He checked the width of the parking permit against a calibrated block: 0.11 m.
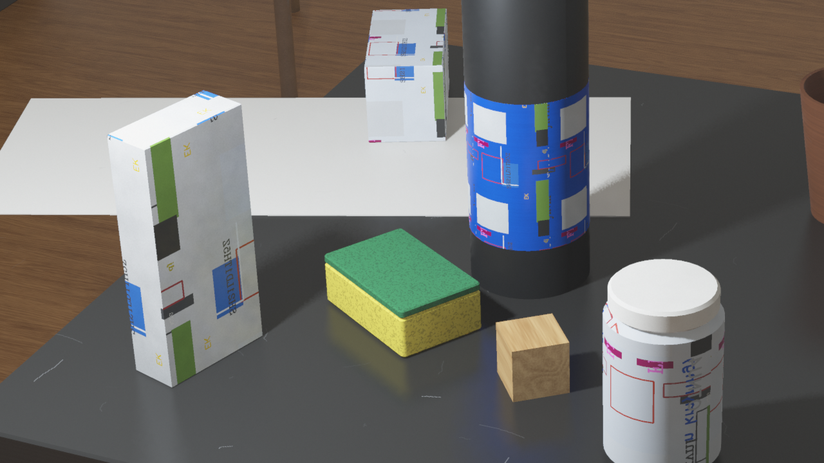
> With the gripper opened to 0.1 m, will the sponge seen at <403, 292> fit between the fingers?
yes
